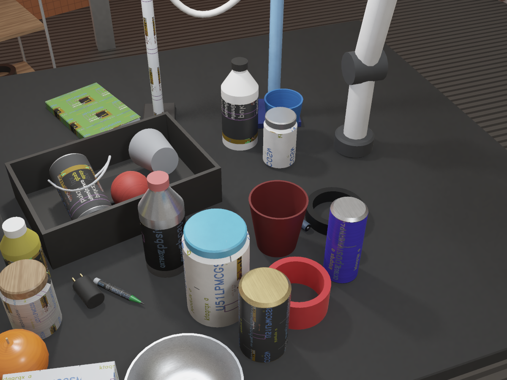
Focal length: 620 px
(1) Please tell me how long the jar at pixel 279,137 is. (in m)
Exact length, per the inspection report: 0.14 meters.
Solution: 0.14
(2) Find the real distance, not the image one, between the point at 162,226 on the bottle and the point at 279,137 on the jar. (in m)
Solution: 0.395
